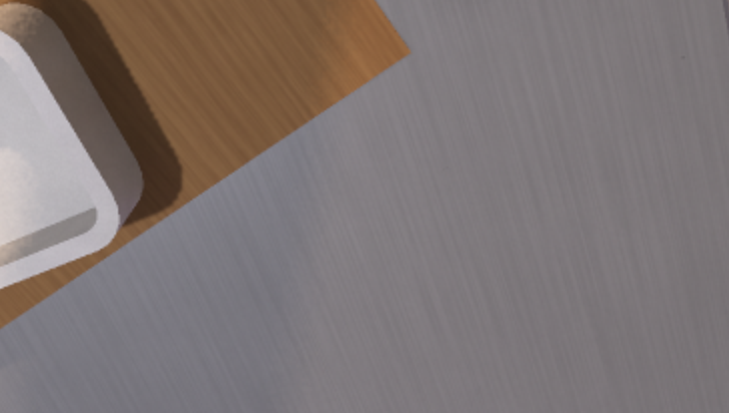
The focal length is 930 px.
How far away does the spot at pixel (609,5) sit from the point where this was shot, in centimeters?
~29.6 cm
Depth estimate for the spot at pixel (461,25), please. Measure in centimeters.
~30.2 cm
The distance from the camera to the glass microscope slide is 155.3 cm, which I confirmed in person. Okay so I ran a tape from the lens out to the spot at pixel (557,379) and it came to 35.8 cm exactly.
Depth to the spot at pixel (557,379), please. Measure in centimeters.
35.8 cm
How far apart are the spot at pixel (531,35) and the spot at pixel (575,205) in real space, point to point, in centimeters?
~6.2 cm
